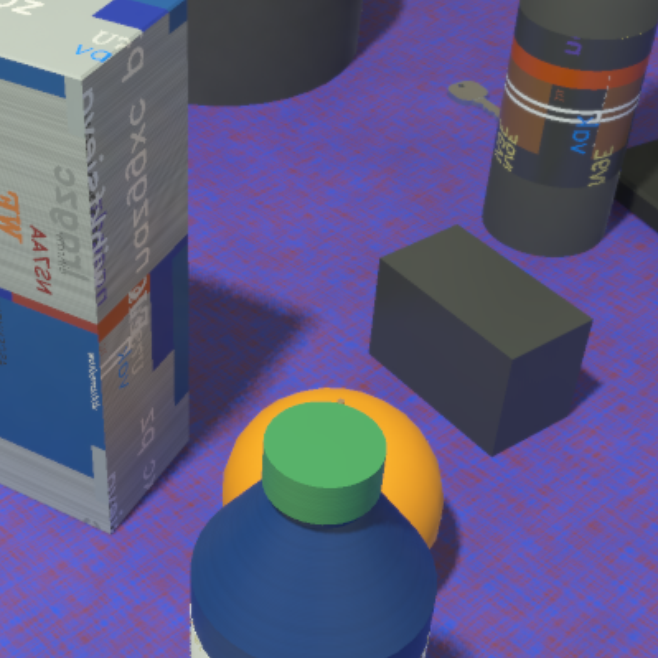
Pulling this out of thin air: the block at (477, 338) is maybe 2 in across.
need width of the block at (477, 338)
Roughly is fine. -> The physical width of the block at (477, 338) comes out to 3 in.
